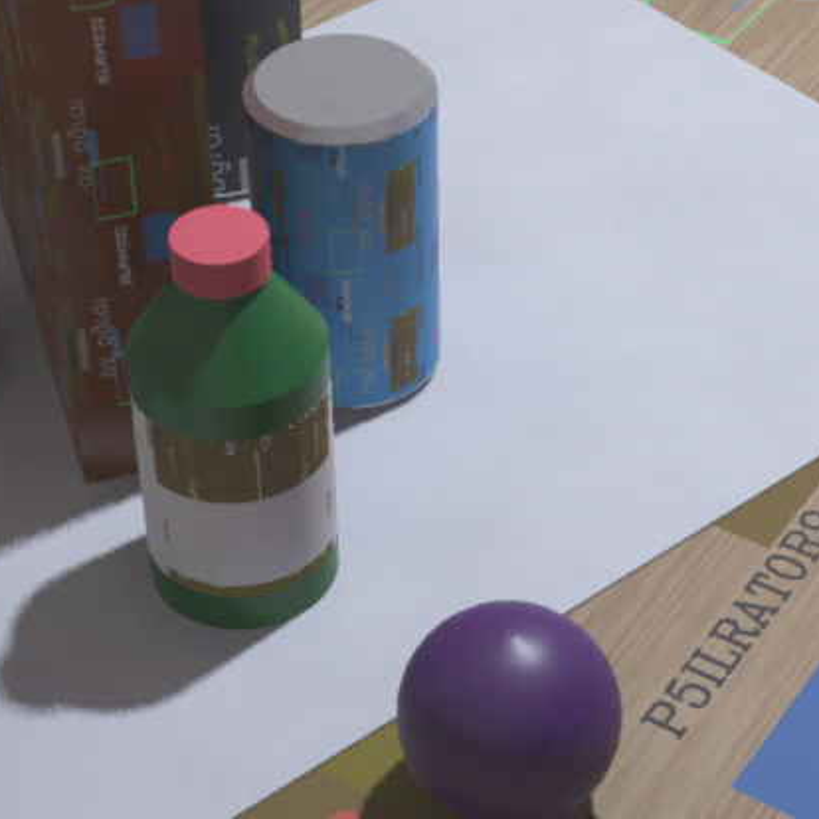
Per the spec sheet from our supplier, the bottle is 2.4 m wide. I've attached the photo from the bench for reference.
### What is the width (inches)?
That 2.4 m doesn't fit this picture. I'd estimate 2.4 inches.

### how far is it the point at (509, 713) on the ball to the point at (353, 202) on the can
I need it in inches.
8 inches

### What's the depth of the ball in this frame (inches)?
26.9 inches

